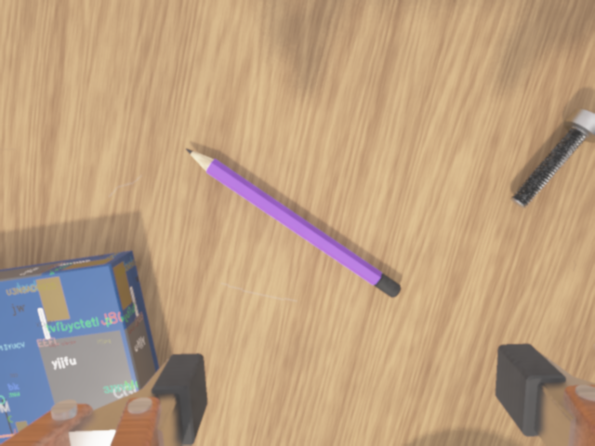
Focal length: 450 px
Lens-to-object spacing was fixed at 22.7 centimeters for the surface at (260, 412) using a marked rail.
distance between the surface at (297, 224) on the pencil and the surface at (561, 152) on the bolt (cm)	11.6
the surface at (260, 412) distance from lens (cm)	22.7
